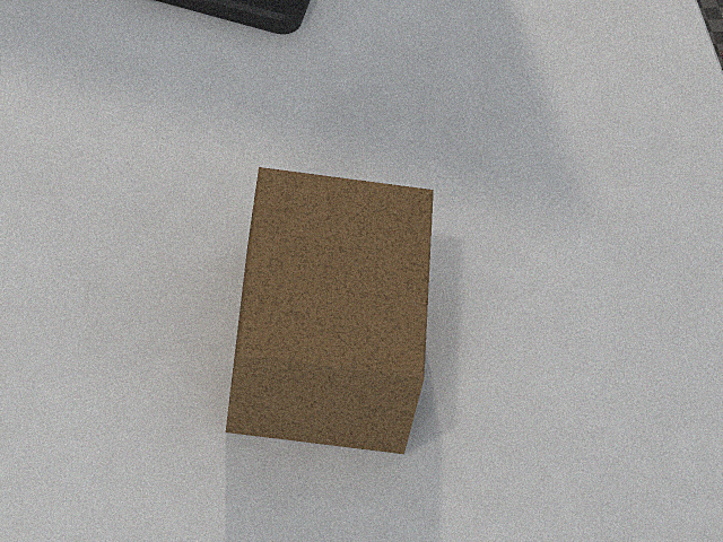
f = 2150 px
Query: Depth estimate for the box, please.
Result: Approximately 0.753 meters.
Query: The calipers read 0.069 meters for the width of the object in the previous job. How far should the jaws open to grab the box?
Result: Approximately 0.065 meters.
